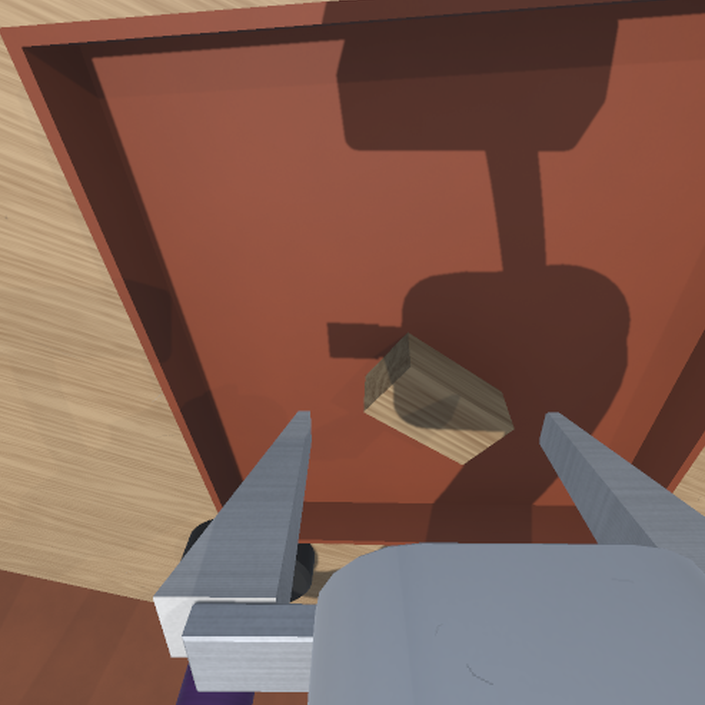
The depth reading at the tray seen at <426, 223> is 144 mm.
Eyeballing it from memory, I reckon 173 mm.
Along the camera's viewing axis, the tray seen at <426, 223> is 144 mm out.
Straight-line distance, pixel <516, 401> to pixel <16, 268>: 220 mm.
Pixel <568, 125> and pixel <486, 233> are 38 mm apart.
